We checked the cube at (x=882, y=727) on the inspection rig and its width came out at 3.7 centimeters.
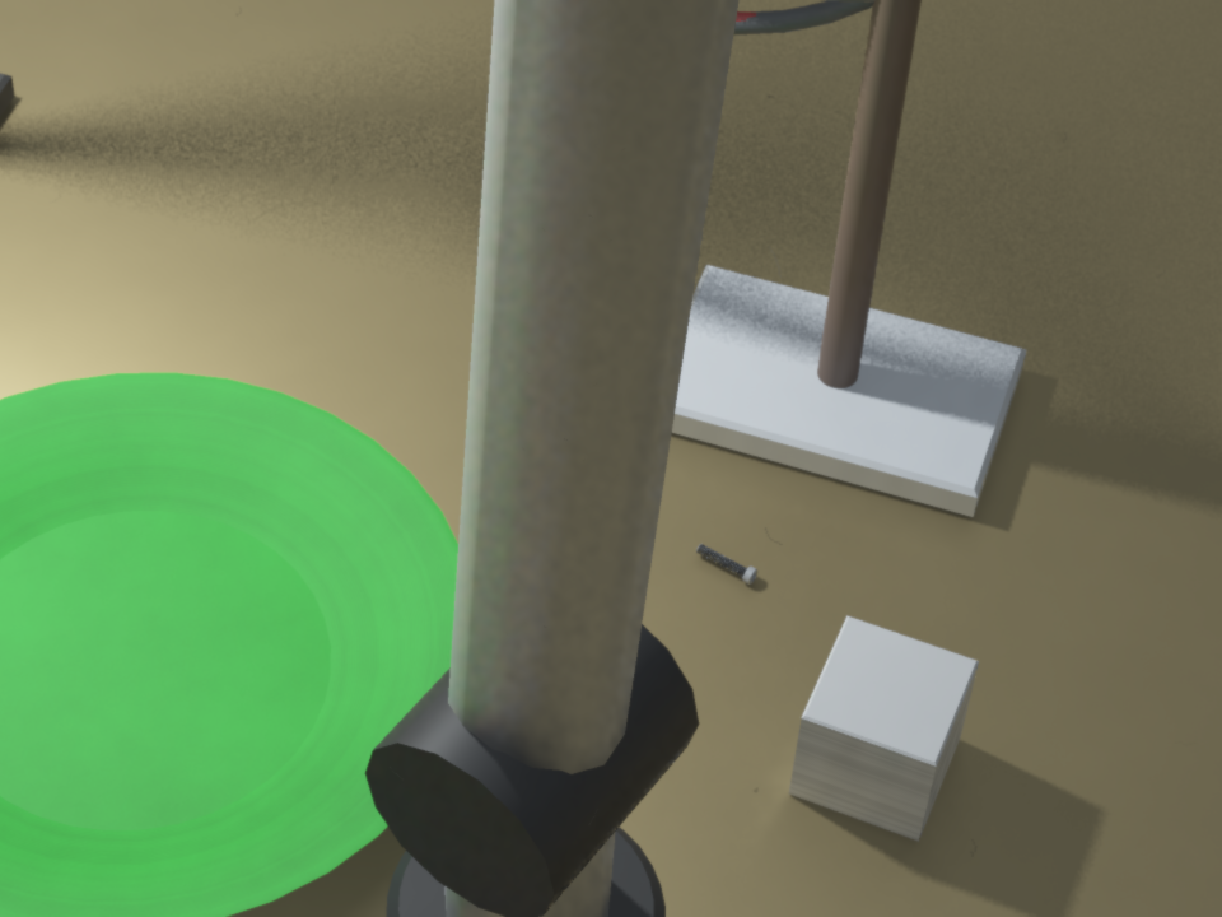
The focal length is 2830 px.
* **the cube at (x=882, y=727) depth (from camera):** 69.5 centimeters
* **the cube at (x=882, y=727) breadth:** 3.7 centimeters
